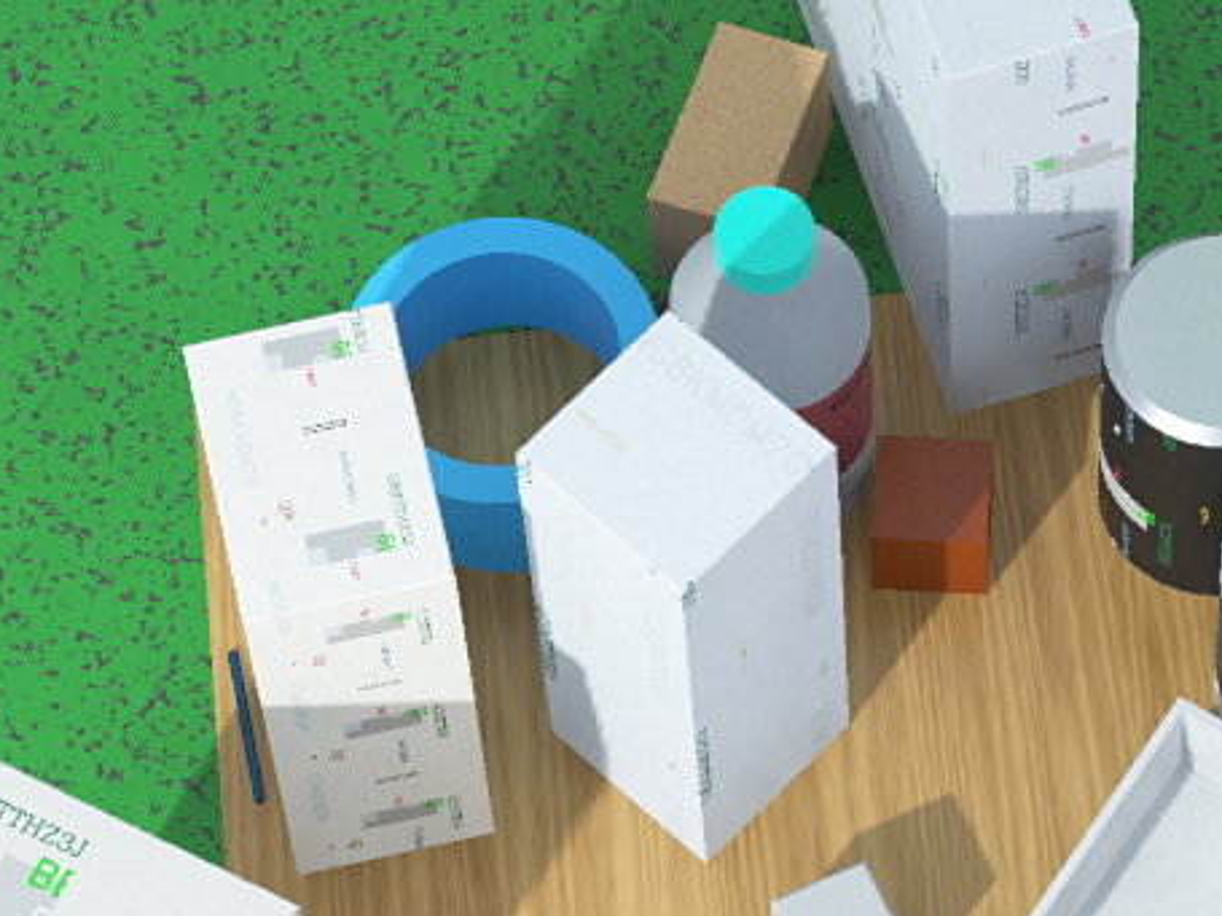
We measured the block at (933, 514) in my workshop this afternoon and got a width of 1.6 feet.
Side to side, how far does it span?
That 1.6 feet doesn't fit this picture. I'd estimate 0.1 feet.
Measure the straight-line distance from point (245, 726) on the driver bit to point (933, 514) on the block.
0.7 feet
